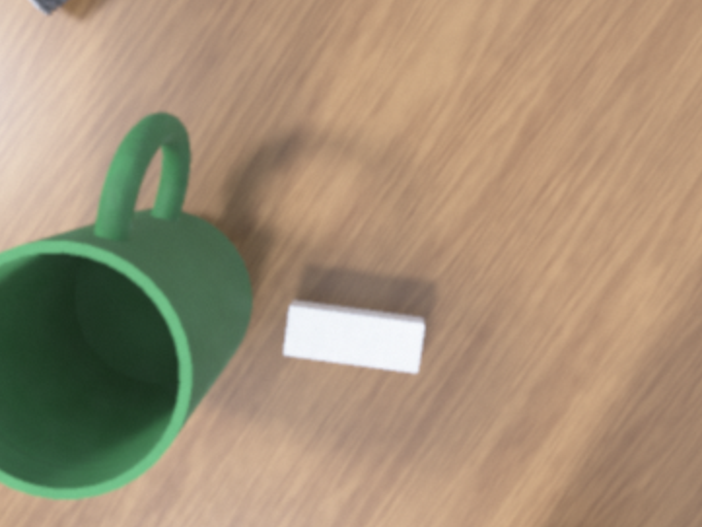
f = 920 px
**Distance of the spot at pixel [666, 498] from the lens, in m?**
roughly 0.359 metres

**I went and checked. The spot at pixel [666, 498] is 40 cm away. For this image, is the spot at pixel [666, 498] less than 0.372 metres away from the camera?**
no

